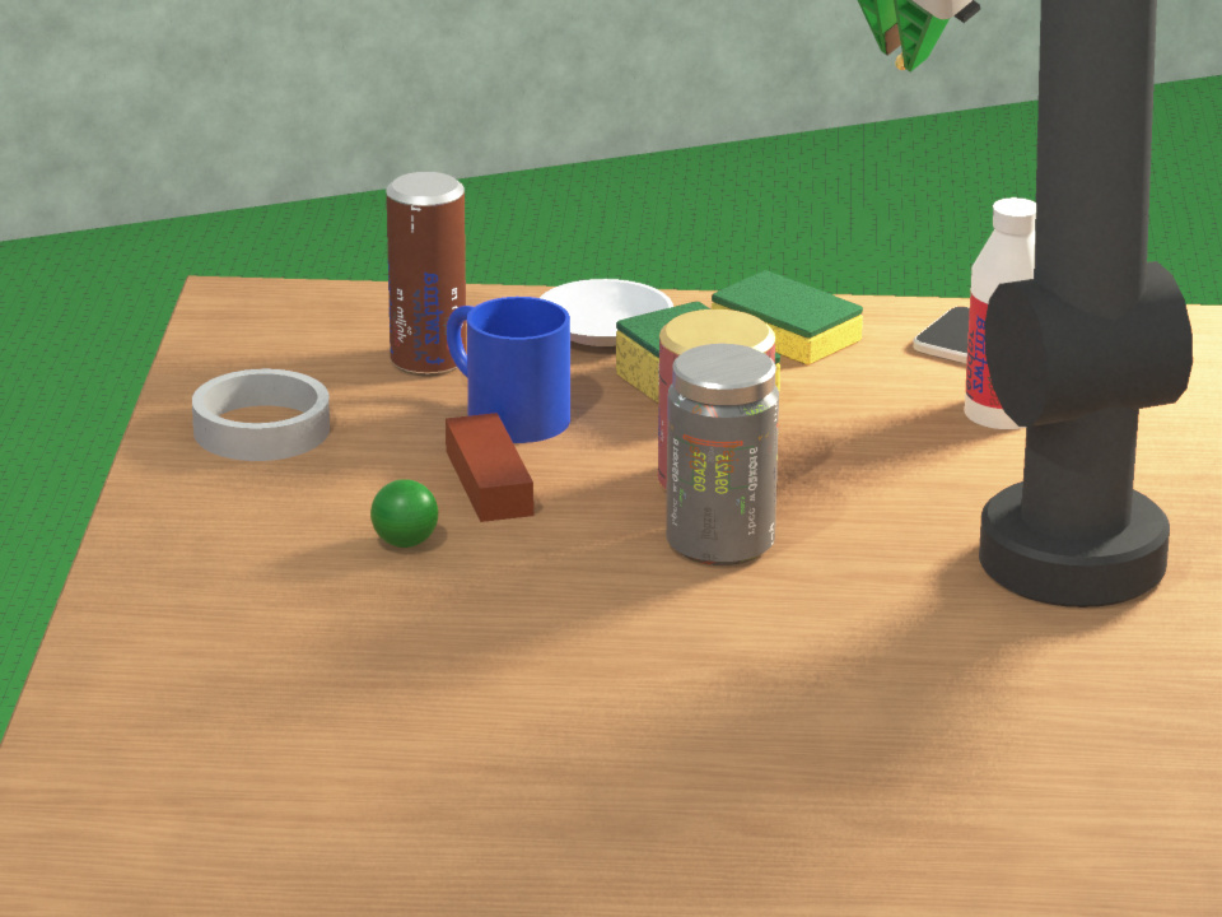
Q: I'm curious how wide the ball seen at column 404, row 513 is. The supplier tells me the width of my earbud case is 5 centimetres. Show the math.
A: Depth: about 230.9 cm
Edge pixels: (371, 513), (437, 513)
Size in pixels = 437 - 371 = 66 px
Focal length: about 3690 px
True size = depth * size in pixels / focal length = 230.9 * 66 / 3690 = 4.1 cm
